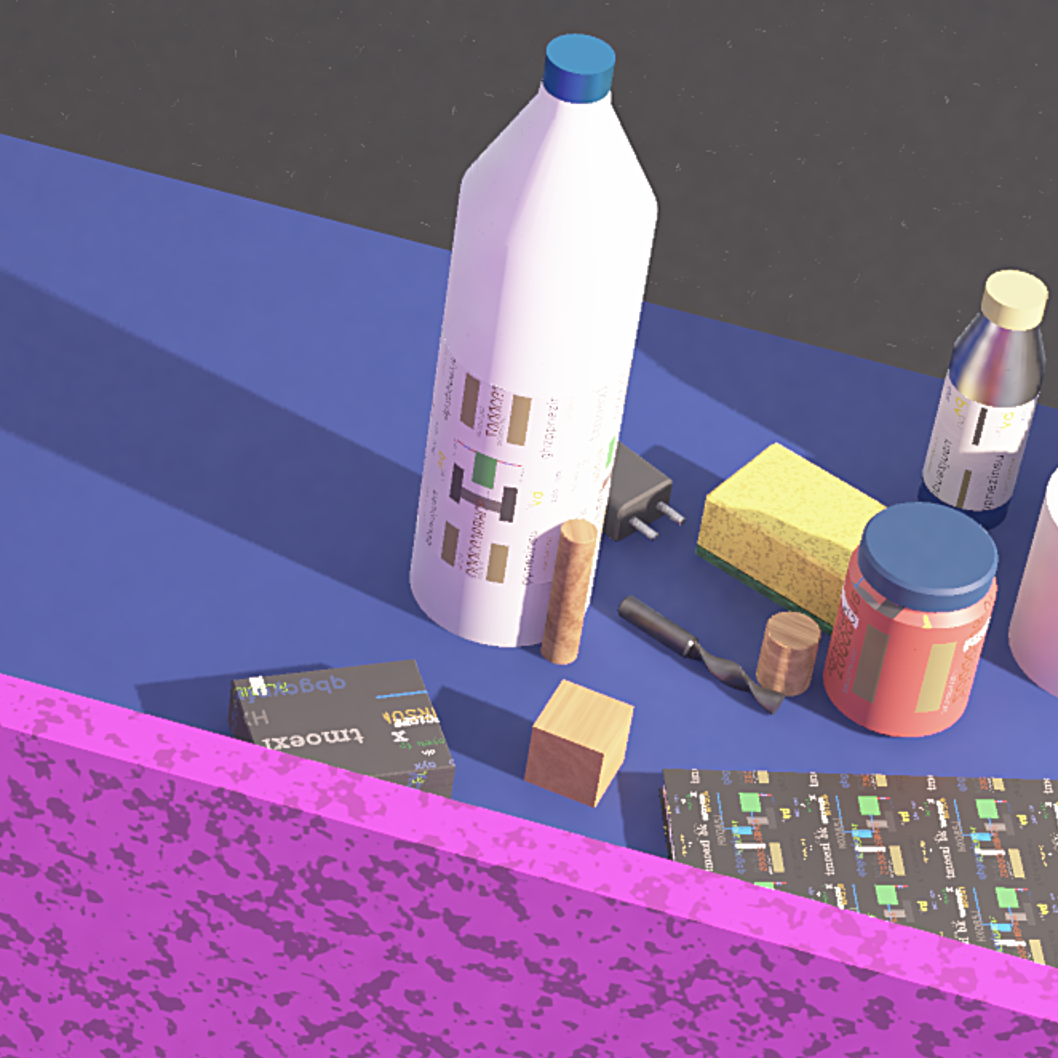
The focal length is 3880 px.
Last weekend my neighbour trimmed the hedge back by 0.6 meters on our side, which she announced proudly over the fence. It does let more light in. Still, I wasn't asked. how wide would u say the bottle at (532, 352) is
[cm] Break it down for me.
Distance ≈ 175.1 cm
Edge pixels: (444, 326), (632, 353)
Size in the image = √((632 − 444)² + (353 − 326)²) = 190 px
Real size = distance × size in the image / focal length = 175.1 × 190 / 3880 = 8.6 cm
